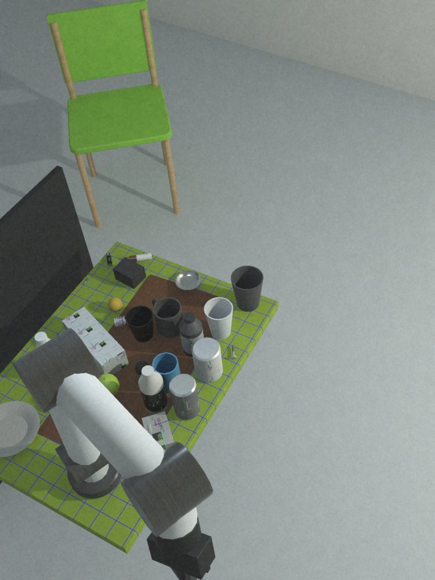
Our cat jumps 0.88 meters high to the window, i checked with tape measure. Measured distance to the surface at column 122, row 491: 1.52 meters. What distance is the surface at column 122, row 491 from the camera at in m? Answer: 1.52
